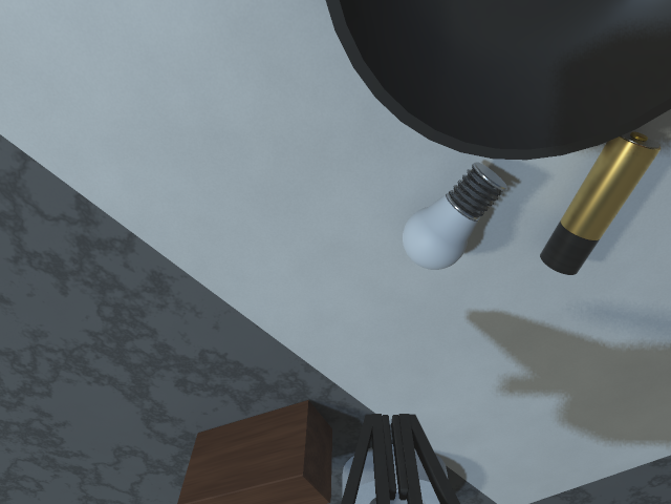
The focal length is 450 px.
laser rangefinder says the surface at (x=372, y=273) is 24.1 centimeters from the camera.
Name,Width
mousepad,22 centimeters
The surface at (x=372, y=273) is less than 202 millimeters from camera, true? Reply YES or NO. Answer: NO
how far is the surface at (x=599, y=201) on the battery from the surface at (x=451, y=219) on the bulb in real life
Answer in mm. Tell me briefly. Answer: 64 millimeters
